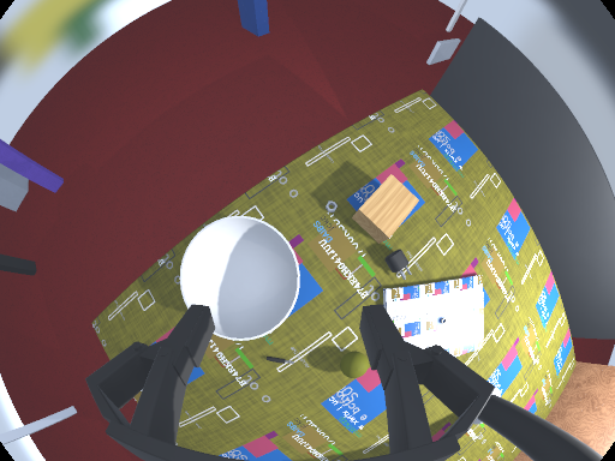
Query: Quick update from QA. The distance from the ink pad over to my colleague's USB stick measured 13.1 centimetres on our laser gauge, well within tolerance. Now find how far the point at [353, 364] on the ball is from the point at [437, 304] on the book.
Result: 17.5 centimetres.
